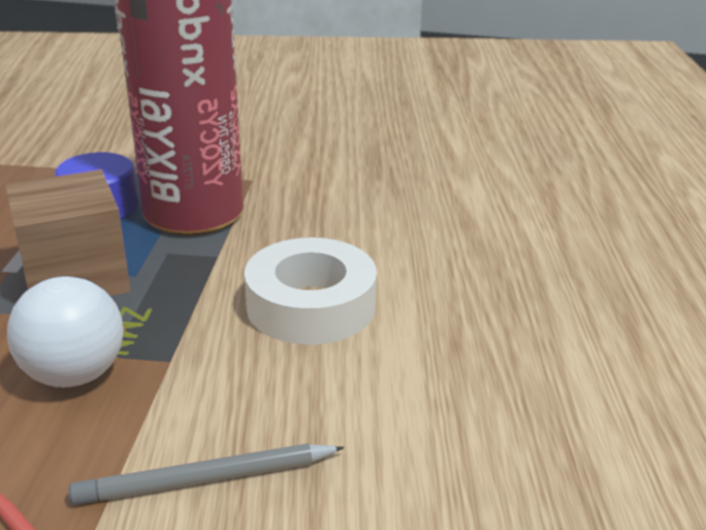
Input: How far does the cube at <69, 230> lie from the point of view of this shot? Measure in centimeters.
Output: 38
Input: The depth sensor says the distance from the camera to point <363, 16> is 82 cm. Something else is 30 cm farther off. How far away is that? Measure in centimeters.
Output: 112
